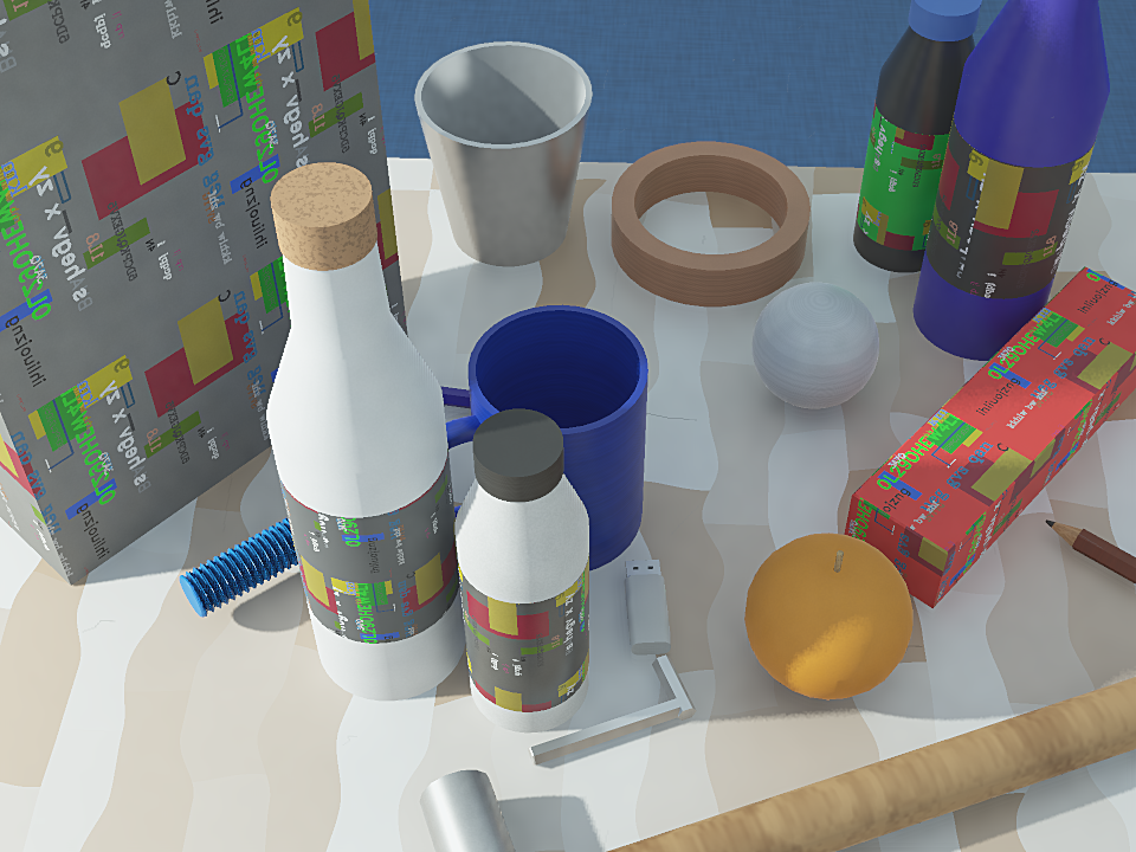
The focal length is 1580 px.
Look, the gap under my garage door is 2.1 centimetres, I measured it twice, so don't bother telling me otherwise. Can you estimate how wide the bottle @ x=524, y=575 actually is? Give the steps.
Distance ≈ 55.3 cm
Edges: (459, 570), (588, 570)
Span in the image = 588 − 459 = 129 px
Physical span = distance × span in the image / focal length = 55.3 × 129 / 1580 = 4.5 cm
